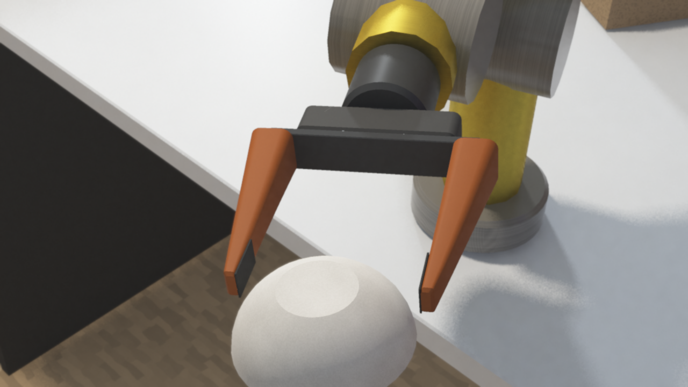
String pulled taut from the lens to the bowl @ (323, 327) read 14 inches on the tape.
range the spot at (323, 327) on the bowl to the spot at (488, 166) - 4.4 inches
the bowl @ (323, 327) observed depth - 14 inches
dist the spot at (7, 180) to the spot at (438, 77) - 31 inches
